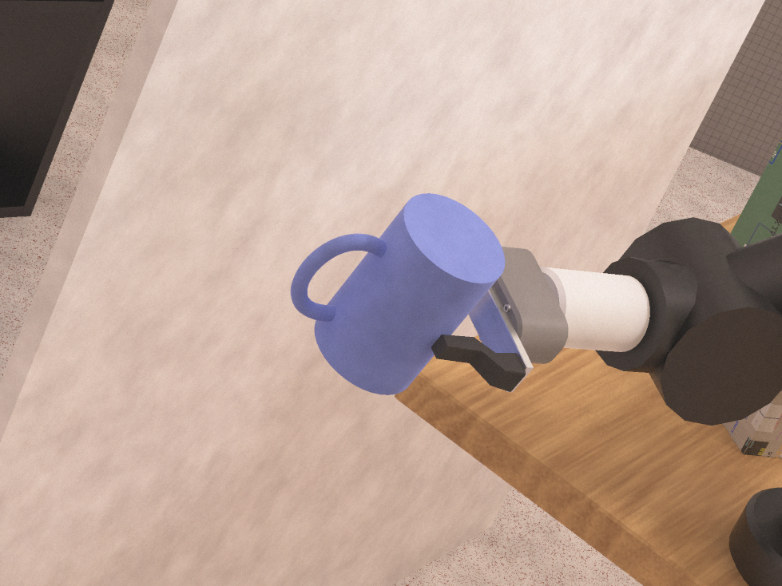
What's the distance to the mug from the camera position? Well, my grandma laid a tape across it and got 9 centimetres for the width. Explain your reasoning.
Physical span = 9.0 cm (as stated)
Endpoints: (326, 359), (457, 202)
Apparent span = sqrt((457 - 326)^2 + (359 - 202)^2) = 204 px
Focal length: about 2550 px
Depth = focal length * physical span / apparent span = 2550 * 9.0 / 204 = 112.5 cm
